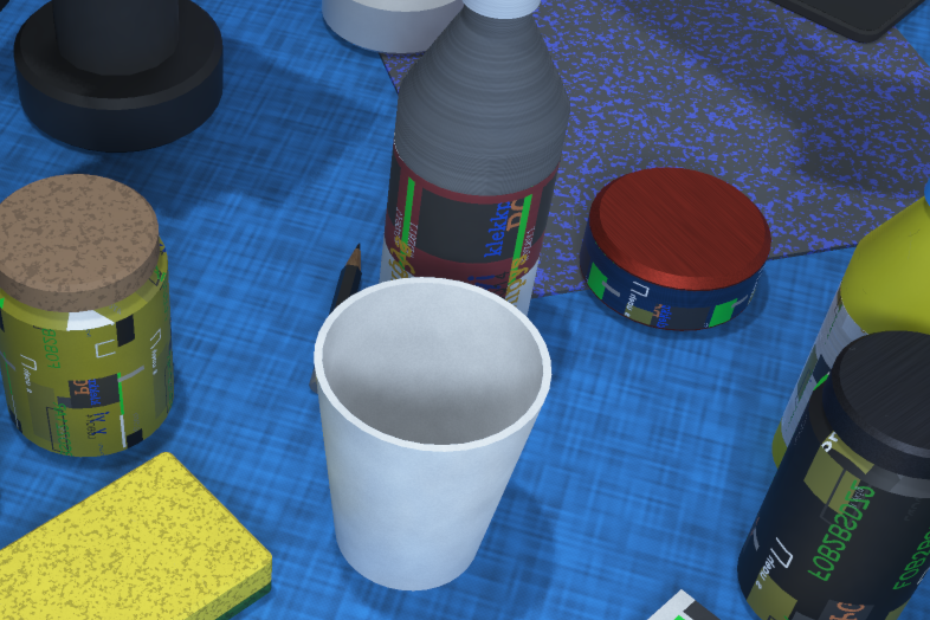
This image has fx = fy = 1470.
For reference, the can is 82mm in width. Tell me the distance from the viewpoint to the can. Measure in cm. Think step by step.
Physical size = 8.2 cm (as stated)
Edges: (585, 226), (761, 270)
Size in the image = sqrt((761 - 585)**2 + (270 - 226)**2) = 181 px
Distance from the camera = focal length * physical size / size in the image = 1470 * 8.2 / 181 = 66.6 cm
